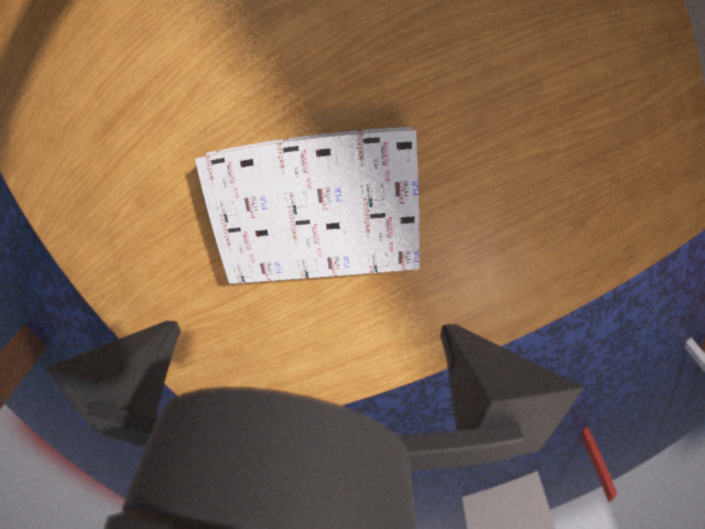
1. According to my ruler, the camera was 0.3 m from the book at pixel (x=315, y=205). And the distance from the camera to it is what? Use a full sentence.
The distance between the lens and the book at pixel (x=315, y=205) is 0.3 m.
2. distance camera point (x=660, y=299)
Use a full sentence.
The range from the camera to point (x=660, y=299) is 1.174 m.
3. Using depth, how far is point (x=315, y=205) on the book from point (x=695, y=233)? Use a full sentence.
The Euclidean distance from point (x=315, y=205) on the book to point (x=695, y=233) measures 0.574 m.
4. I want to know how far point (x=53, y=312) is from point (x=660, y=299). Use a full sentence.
The vector from point (x=53, y=312) to point (x=660, y=299) has a length of 3.133 m.
